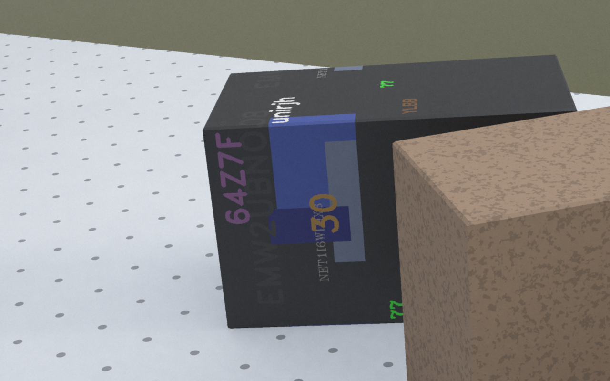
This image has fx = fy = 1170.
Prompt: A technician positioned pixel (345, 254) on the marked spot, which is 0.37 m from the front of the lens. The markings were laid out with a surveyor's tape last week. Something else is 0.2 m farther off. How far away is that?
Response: 0.57 m

